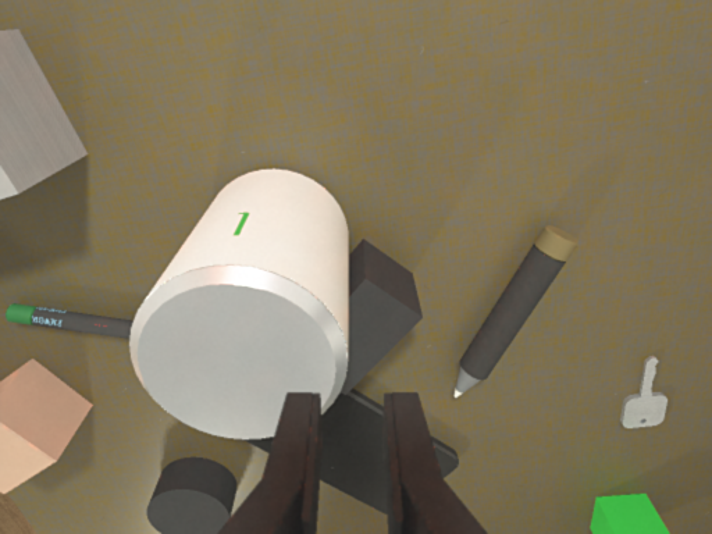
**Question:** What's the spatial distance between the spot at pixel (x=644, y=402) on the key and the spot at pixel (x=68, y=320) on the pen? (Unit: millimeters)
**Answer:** 353mm

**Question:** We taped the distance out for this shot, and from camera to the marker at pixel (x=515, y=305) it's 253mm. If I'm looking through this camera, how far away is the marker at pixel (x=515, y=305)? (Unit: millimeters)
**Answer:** 253mm

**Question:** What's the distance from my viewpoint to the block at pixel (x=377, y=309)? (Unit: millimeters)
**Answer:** 223mm

